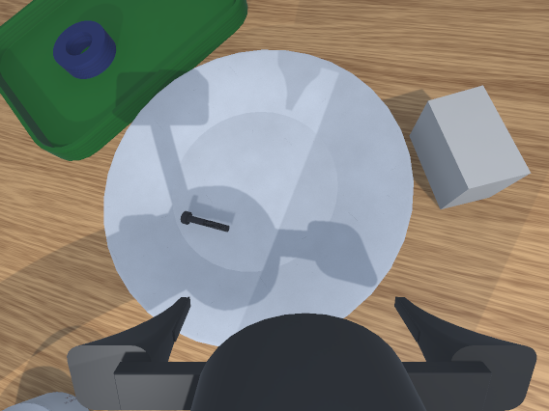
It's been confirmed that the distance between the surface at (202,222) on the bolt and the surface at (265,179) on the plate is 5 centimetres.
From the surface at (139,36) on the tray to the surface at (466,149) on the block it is 26.7 centimetres.
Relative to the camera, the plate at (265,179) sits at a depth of 20.6 centimetres.
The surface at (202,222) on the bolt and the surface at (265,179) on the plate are 5 centimetres apart.
